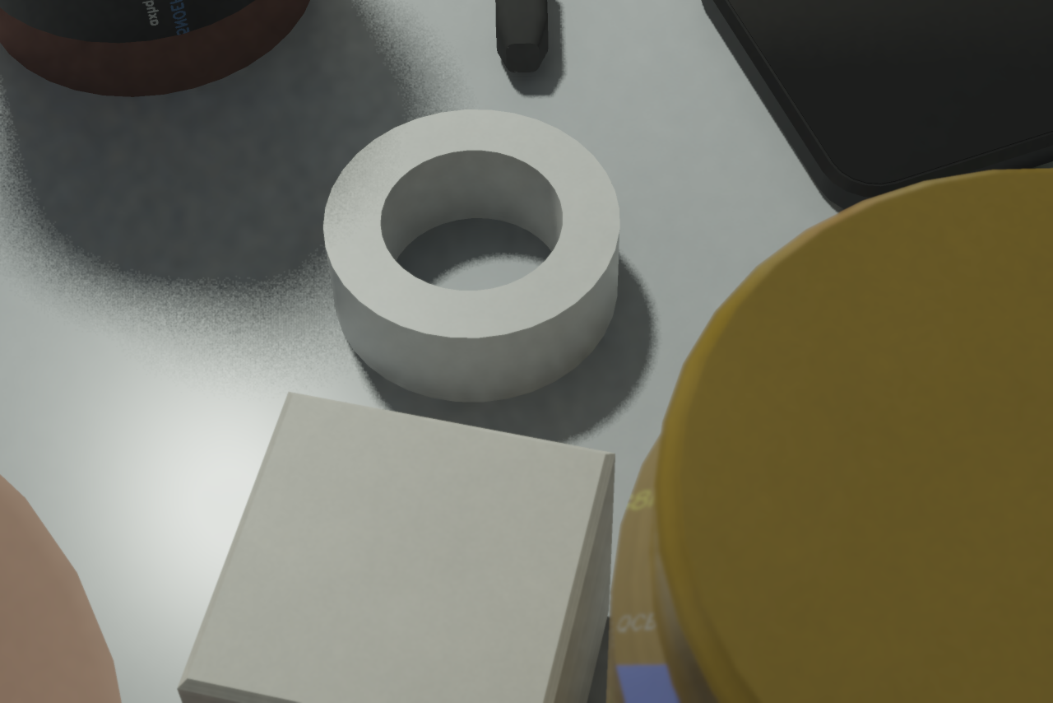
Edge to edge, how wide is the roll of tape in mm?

50 mm

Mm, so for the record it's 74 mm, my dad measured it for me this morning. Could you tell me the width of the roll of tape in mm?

74 mm

